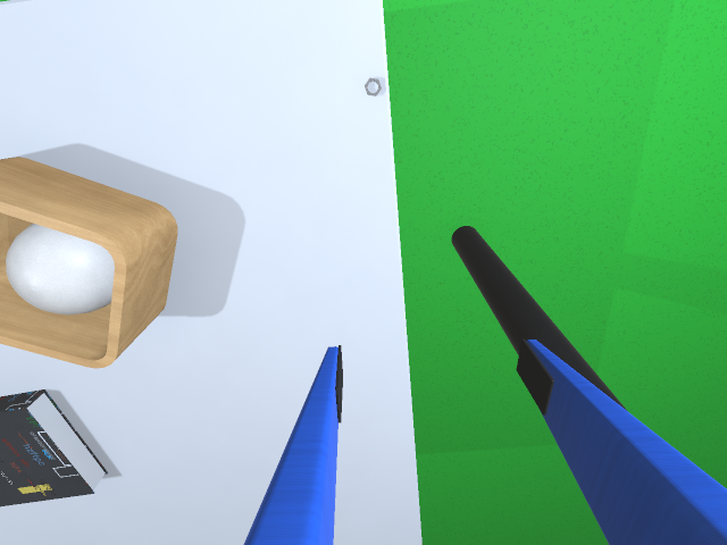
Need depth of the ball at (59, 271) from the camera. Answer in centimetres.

21.8 cm

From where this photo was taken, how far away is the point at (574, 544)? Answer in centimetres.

197.5 cm

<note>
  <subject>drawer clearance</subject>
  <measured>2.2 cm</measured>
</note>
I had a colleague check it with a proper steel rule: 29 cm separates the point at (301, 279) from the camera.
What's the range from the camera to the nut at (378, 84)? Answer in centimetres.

22.6 cm

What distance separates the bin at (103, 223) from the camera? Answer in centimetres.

21.6 cm

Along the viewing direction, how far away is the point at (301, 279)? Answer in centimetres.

29 cm

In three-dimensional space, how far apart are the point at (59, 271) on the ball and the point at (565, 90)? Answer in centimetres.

121.5 cm

